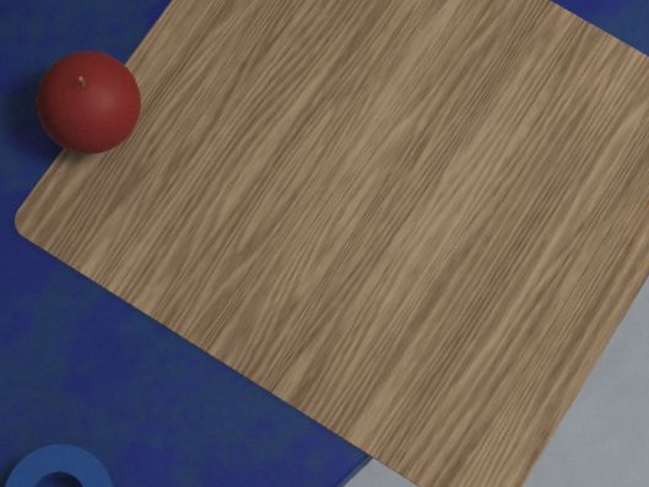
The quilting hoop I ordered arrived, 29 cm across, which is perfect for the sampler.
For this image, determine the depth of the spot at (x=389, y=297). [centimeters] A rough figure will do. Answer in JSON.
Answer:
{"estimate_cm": 115}
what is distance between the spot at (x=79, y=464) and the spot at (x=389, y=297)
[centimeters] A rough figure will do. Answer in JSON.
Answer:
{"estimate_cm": 21}
